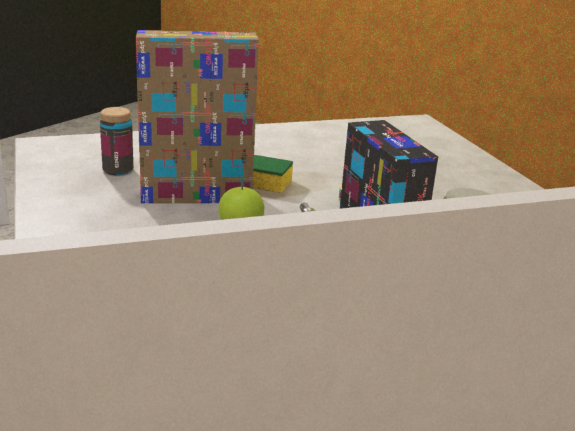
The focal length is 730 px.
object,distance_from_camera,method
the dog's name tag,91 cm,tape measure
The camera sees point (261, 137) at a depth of 164 cm.
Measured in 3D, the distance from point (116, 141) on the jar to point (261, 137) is 39 cm.
